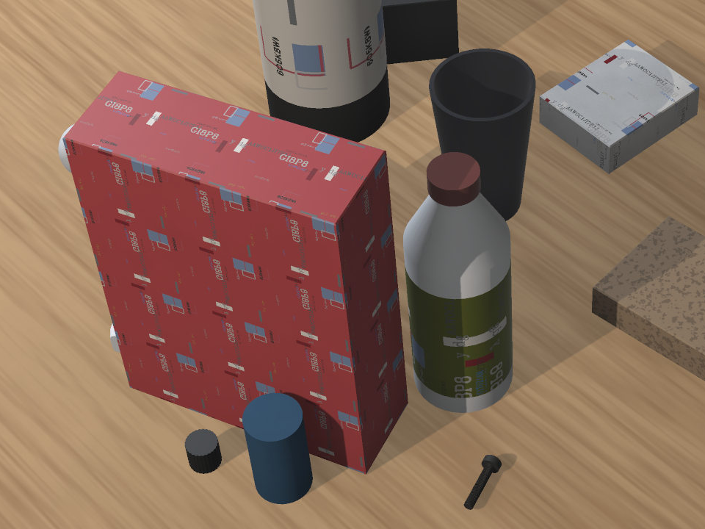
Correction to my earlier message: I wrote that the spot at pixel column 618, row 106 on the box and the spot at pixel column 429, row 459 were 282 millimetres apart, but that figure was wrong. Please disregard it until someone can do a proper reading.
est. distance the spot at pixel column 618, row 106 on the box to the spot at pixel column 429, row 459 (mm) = 308
